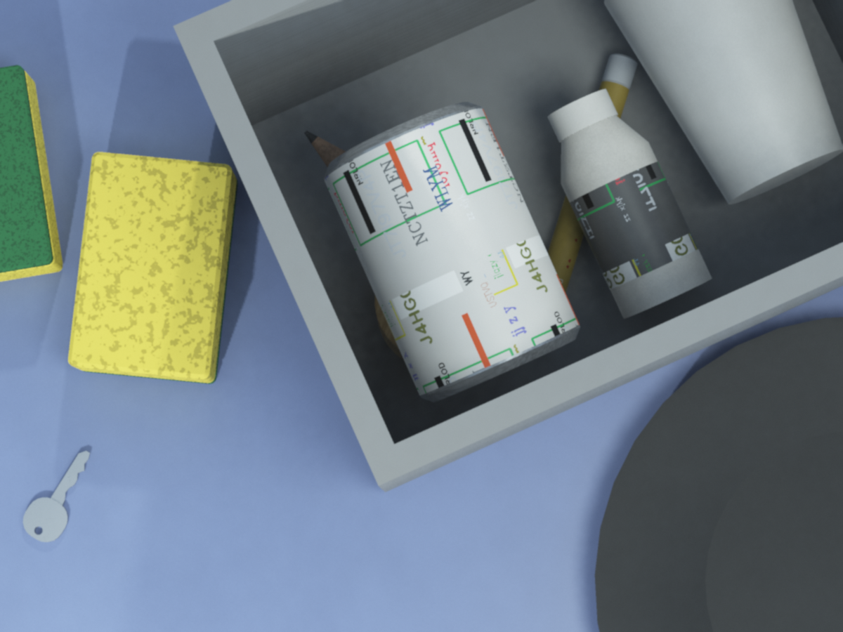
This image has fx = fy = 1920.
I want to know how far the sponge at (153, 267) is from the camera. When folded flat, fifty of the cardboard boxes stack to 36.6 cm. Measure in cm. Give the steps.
Real size ≈ 6.8 cm
Opposite edges: (80, 259), (227, 275)
Apparent size = √((227 - 80)² + (275 - 259)²) = 148 px
Distance = focal length × real size / apparent size = 1920 × 6.8 / 148 = 88.2 cm
